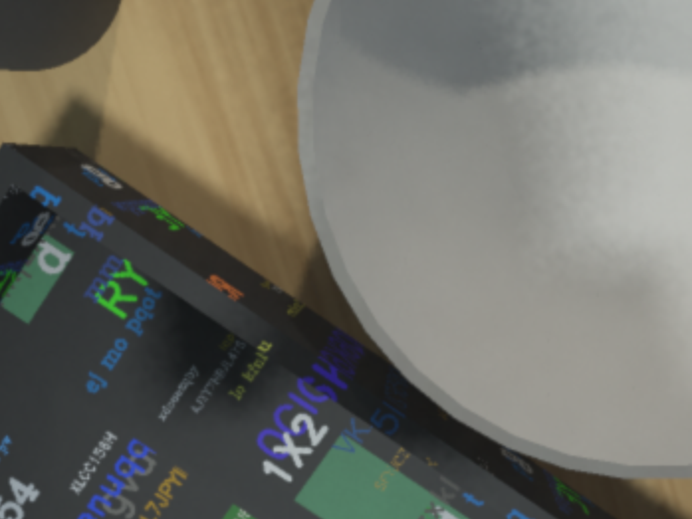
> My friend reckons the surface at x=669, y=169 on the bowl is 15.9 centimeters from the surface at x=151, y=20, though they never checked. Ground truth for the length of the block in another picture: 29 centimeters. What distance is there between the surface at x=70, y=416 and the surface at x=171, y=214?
~6.1 centimeters.
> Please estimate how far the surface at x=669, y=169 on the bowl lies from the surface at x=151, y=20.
~13.8 centimeters.
